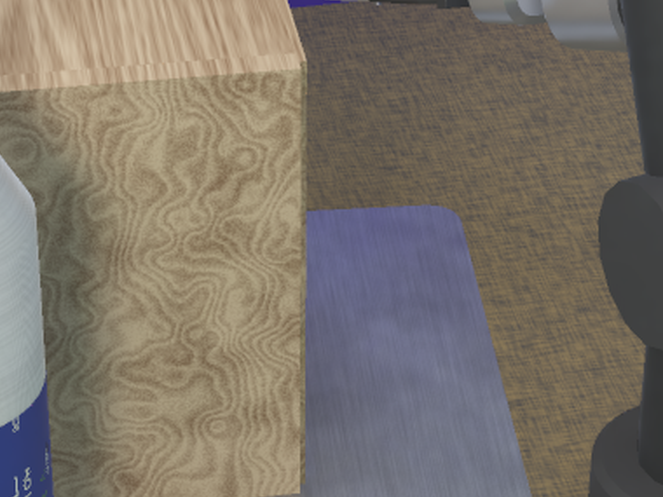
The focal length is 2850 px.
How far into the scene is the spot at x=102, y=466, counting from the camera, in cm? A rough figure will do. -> 132
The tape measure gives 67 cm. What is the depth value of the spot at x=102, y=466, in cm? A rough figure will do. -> 67
